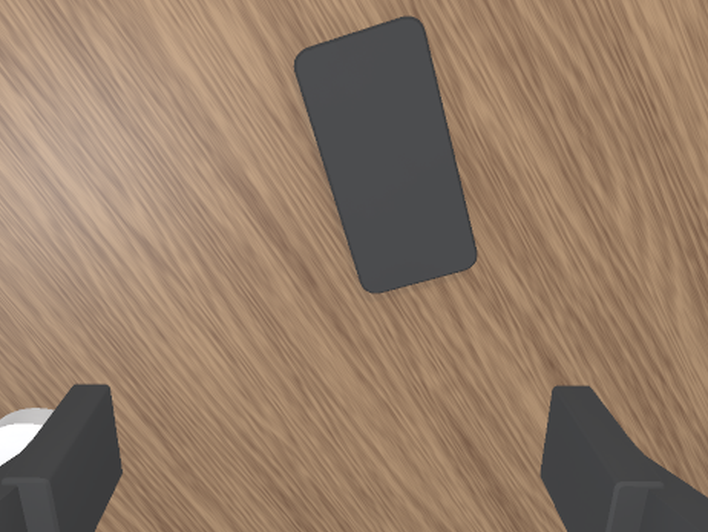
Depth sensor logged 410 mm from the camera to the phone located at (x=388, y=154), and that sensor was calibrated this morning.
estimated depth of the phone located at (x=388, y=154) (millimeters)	410
